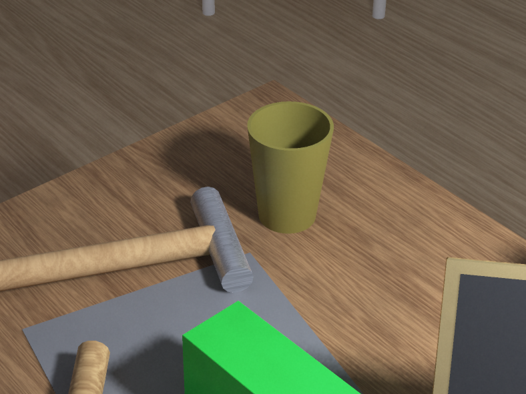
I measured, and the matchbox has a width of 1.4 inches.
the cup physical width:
2.4 inches
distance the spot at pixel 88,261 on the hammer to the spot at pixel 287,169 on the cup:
7.1 inches
